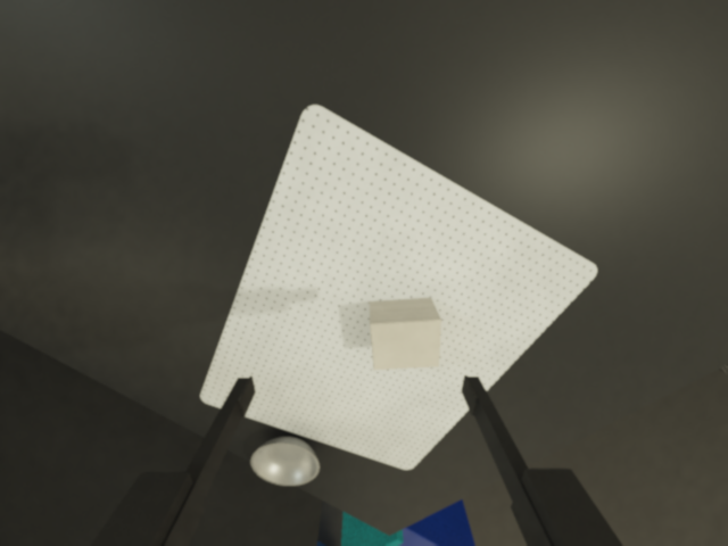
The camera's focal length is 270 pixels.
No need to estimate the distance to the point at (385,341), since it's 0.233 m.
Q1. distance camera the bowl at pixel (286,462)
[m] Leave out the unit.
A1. 0.356

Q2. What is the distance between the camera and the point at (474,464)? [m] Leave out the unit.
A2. 0.364

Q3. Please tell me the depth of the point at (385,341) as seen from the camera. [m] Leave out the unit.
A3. 0.233

